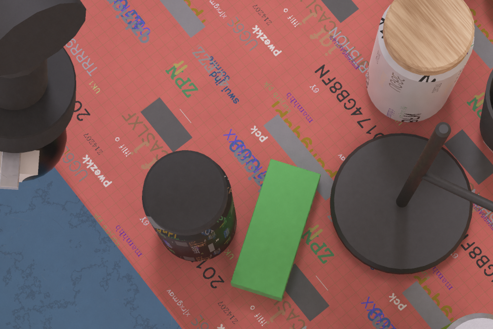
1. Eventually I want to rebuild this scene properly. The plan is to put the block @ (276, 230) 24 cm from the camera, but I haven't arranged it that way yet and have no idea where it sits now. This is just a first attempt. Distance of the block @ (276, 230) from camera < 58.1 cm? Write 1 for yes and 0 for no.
0
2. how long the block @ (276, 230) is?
10.9 cm.
